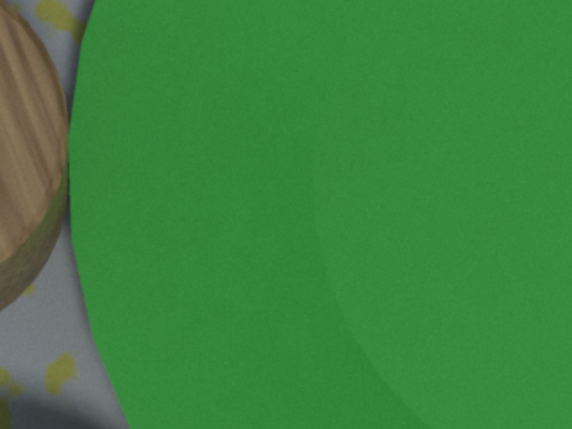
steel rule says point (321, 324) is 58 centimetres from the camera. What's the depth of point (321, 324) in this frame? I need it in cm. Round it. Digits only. 58
